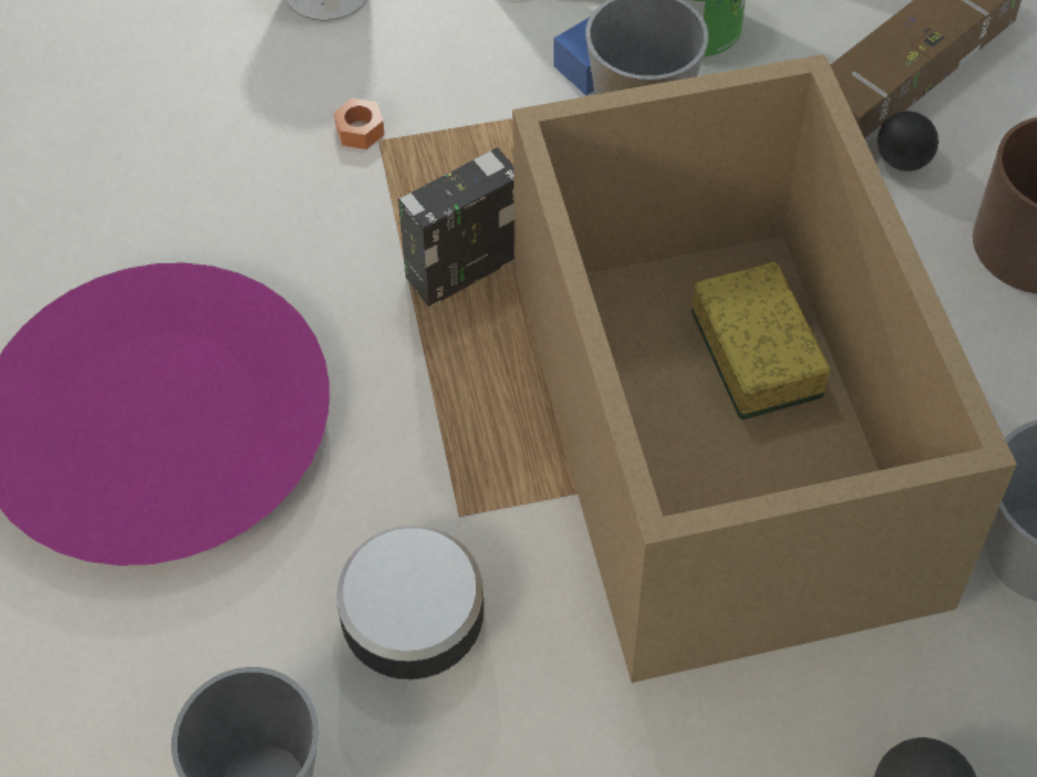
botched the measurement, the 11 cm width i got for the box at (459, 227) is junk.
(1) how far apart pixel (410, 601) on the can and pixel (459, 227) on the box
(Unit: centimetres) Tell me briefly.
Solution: The distance from pixel (410, 601) on the can to pixel (459, 227) on the box is 24.8 cm.
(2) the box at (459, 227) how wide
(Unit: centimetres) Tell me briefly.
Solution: The physical width of the box at (459, 227) comes out to 8.2 cm.
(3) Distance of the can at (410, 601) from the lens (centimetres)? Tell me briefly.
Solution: The can at (410, 601) sits 101.6 cm from the camera.
